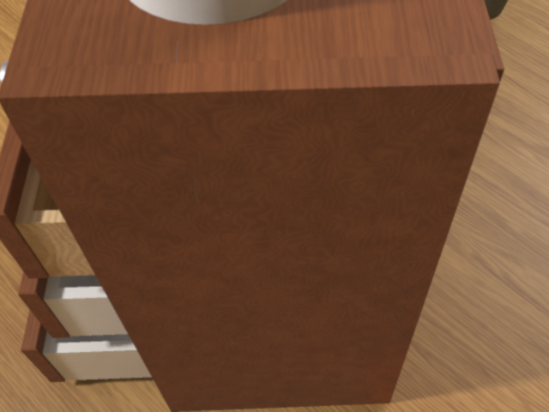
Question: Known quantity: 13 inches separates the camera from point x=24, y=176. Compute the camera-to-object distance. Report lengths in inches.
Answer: 13 inches

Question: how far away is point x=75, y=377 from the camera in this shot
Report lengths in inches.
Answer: 19.2 inches

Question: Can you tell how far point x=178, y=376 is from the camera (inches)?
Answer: 16.9 inches

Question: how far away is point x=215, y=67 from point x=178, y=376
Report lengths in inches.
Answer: 10.4 inches

